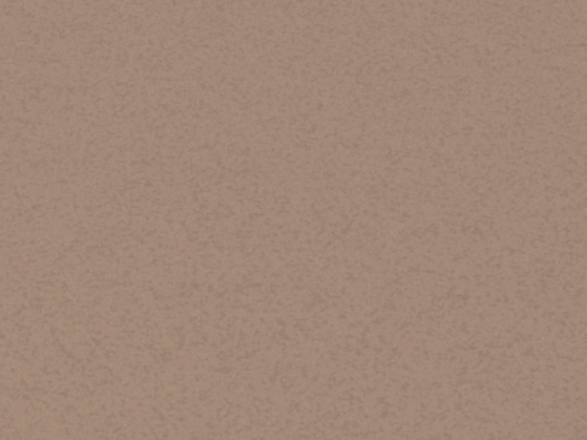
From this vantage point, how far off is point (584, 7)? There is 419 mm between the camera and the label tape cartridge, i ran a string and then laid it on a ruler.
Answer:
about 394 mm
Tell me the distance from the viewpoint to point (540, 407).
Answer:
about 311 mm
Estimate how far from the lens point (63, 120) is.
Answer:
about 367 mm
